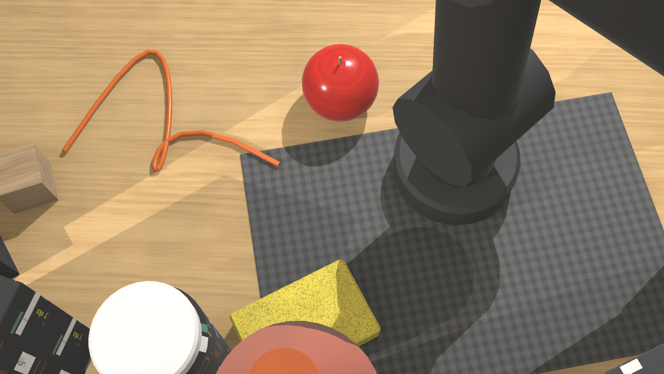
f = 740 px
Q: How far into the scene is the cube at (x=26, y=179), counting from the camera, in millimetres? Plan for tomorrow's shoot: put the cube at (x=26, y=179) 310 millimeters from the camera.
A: Around 629 millimeters.
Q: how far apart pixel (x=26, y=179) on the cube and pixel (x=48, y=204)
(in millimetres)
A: About 41 millimeters, straight-line.
